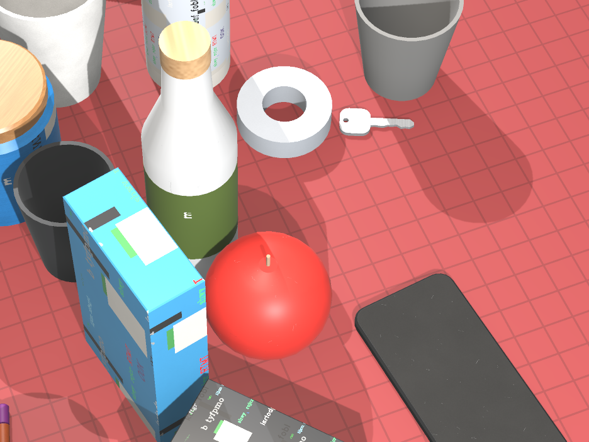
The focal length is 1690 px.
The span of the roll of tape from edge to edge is 6.8 centimetres.
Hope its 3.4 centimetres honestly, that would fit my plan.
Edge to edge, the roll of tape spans 6.8 centimetres.
